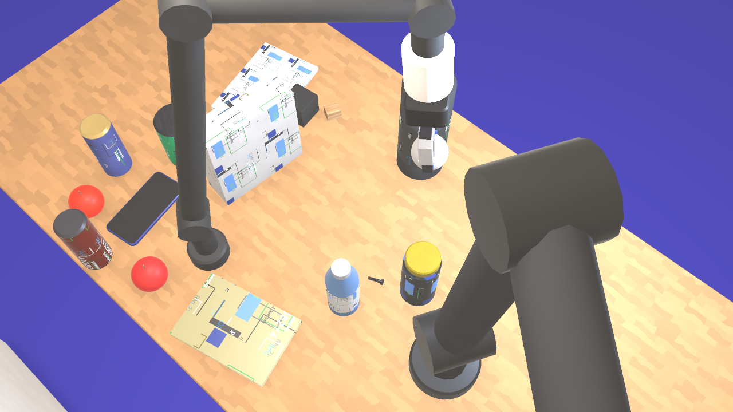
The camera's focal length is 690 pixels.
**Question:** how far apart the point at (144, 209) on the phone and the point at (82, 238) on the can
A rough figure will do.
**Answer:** about 16 cm

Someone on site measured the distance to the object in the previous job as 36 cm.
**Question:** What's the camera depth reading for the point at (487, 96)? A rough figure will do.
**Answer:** about 235 cm

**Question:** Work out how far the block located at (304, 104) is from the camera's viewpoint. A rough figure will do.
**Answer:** about 131 cm

